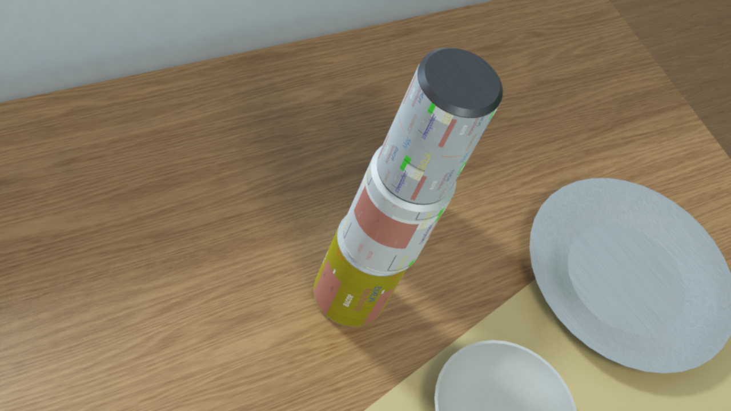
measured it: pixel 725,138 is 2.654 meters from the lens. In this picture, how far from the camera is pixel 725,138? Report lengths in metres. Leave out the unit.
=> 2.654
